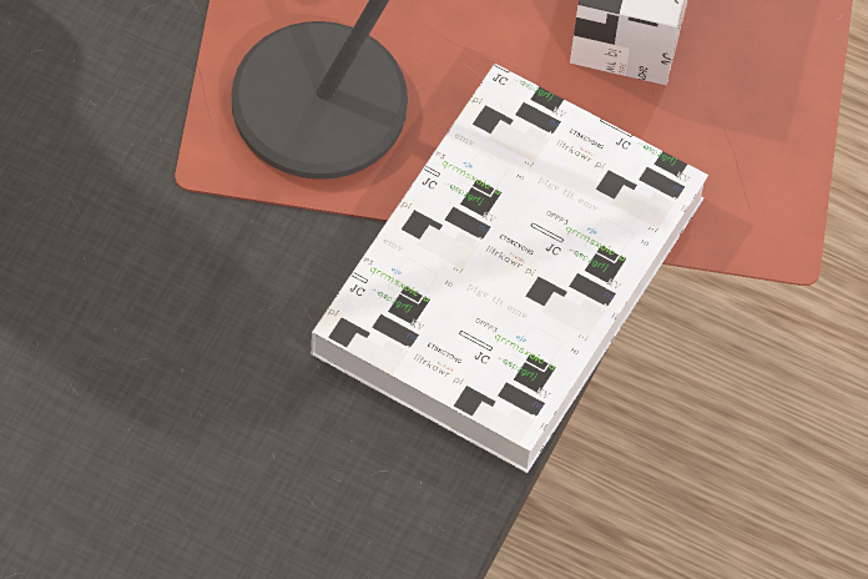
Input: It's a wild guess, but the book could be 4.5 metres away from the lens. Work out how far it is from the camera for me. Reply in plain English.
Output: Roughly 3.34 metres.
